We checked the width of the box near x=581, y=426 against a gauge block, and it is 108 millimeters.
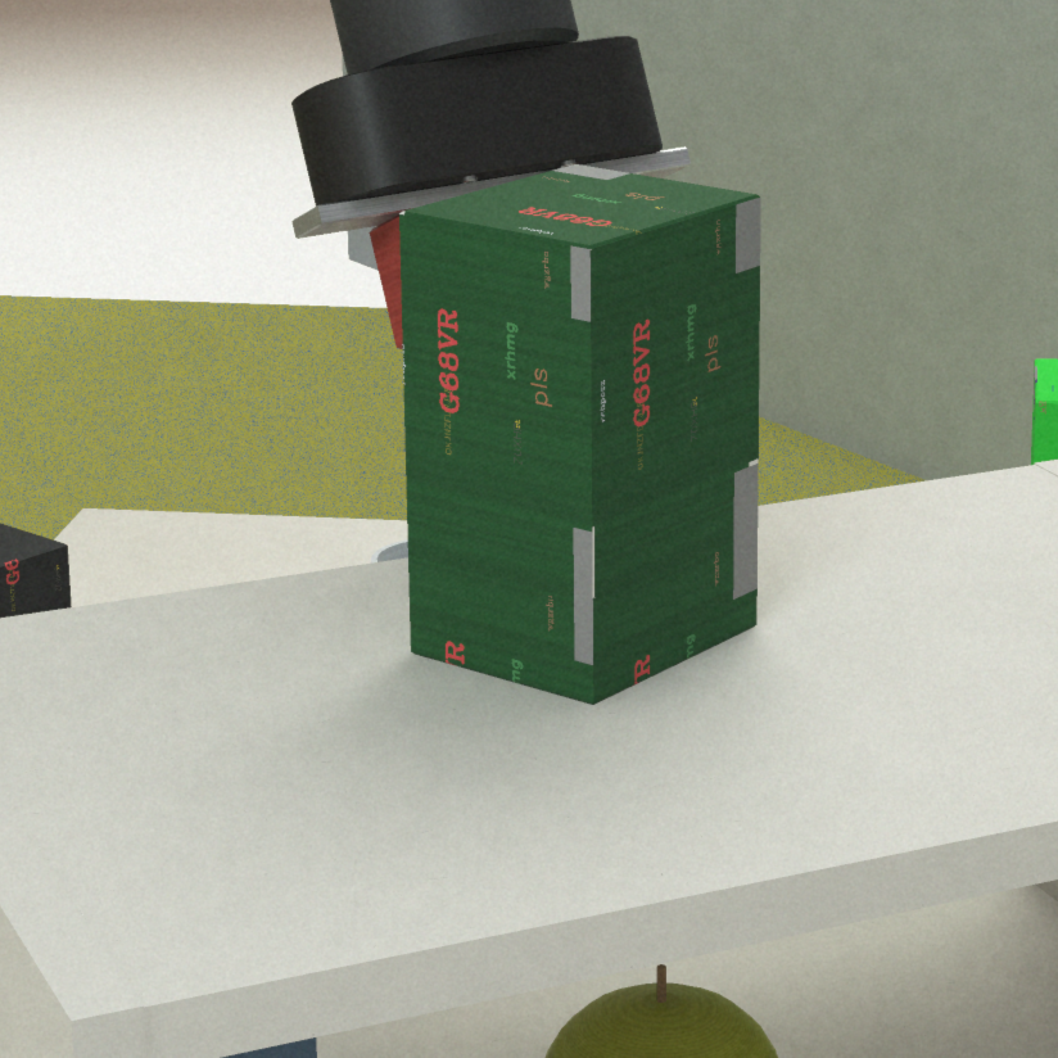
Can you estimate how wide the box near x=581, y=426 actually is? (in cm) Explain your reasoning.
Real size = 10.8 cm (your figure)
No estimate is needed, so the answer is 10.8 cm.
